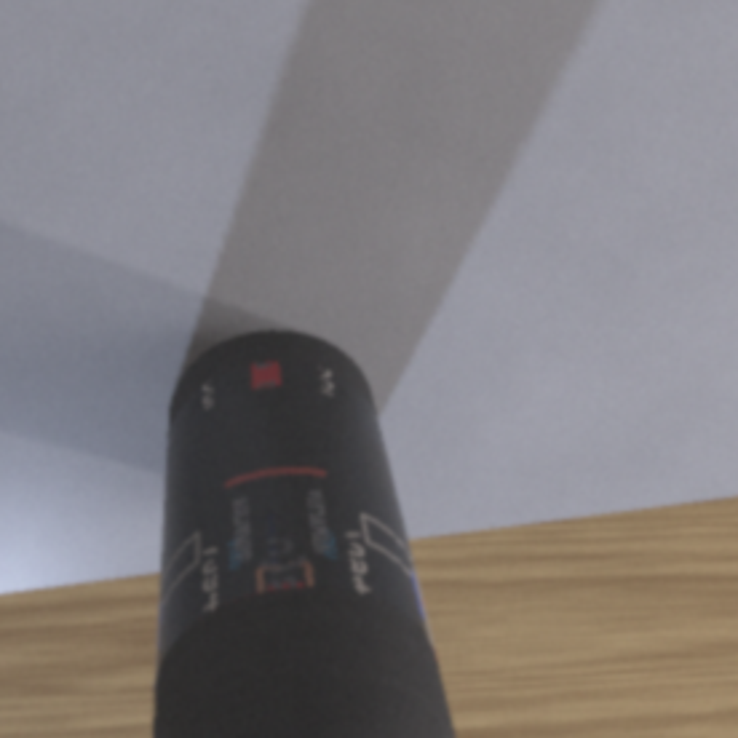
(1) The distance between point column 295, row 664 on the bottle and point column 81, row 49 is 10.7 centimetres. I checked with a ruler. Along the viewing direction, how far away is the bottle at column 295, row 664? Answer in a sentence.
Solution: The distance between the lens and the bottle at column 295, row 664 is 14.5 centimetres.
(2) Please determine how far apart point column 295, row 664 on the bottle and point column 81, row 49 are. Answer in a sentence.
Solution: A straight line from point column 295, row 664 on the bottle to point column 81, row 49 would be 10.7 centimetres long.
